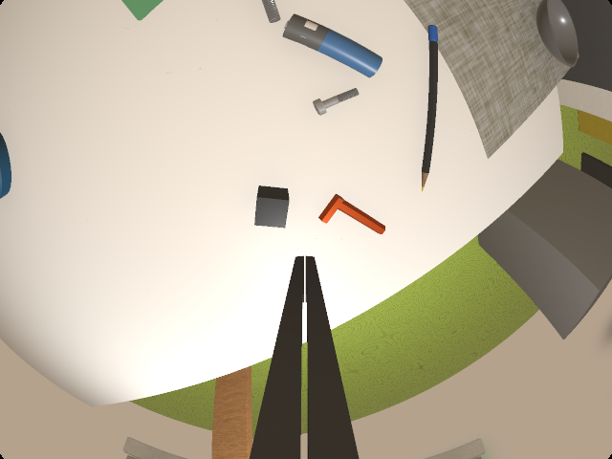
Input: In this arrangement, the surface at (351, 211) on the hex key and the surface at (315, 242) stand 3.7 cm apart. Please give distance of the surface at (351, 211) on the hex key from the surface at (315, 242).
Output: It comes to 3.7 cm.
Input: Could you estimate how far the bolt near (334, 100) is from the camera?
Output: 11.9 cm from the camera.
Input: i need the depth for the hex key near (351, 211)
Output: It's 15.8 cm away.
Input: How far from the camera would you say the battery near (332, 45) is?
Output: Depth: 9.6 cm.
